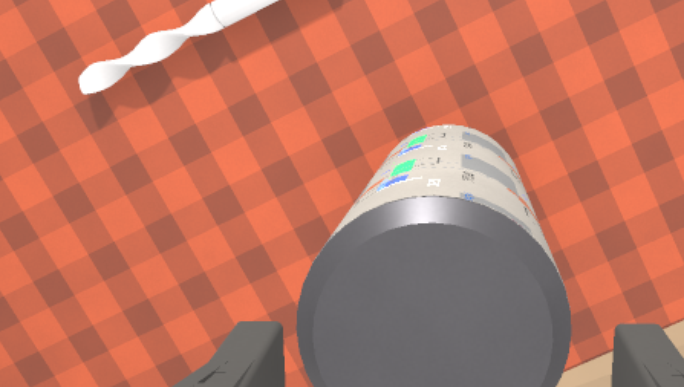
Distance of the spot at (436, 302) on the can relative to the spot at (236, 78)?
15.8 centimeters
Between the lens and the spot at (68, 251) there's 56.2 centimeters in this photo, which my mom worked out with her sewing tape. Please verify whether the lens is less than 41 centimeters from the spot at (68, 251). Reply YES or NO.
NO
